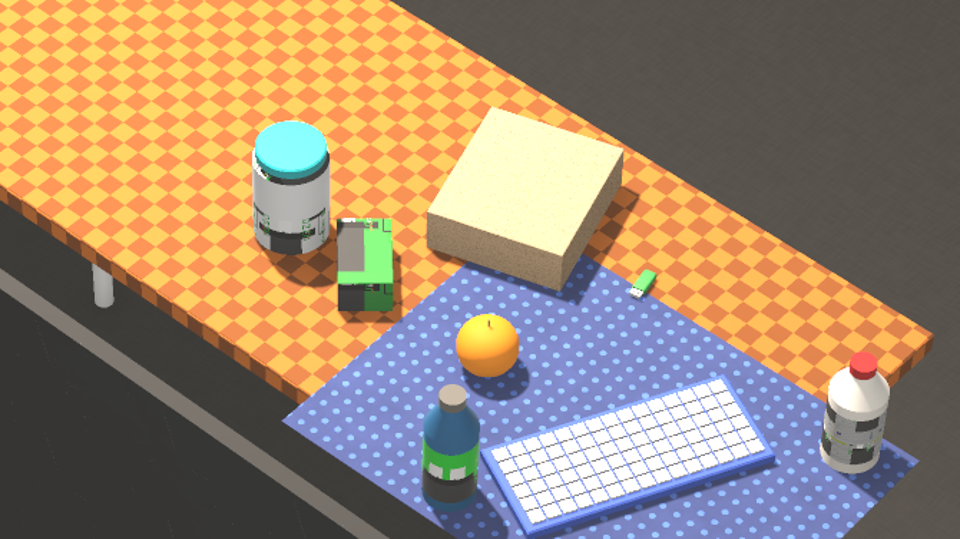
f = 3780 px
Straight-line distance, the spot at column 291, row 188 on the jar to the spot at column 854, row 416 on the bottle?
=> 0.7 meters.
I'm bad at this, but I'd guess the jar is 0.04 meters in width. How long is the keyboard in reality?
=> 0.3 meters.
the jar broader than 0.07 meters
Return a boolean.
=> True
